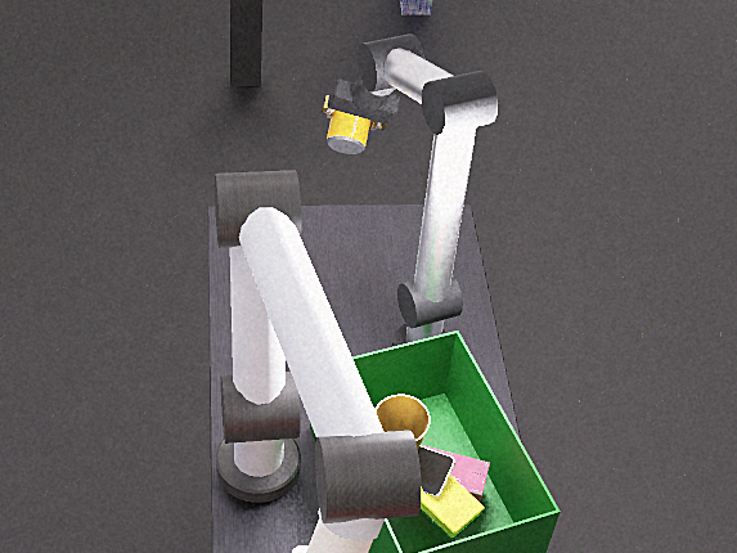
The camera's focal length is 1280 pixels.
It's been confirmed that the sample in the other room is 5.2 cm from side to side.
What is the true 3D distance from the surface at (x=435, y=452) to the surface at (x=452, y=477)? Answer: 5 cm
